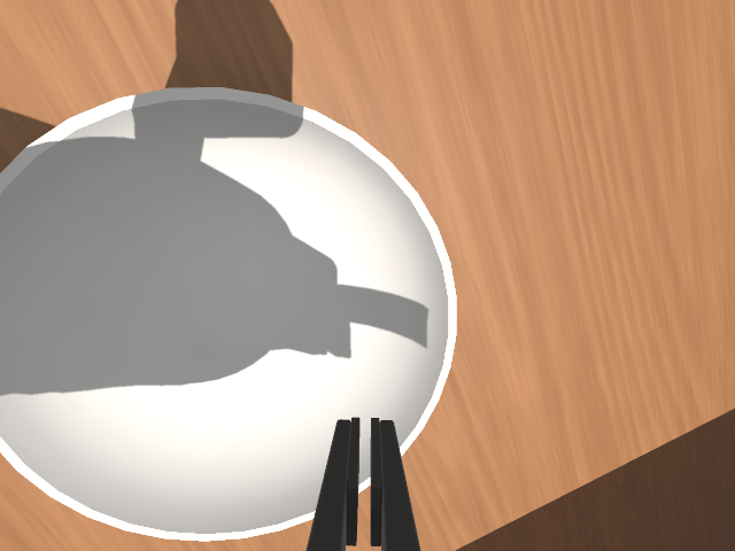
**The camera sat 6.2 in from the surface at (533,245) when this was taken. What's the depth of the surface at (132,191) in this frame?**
4.4 in

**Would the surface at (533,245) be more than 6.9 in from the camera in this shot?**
no

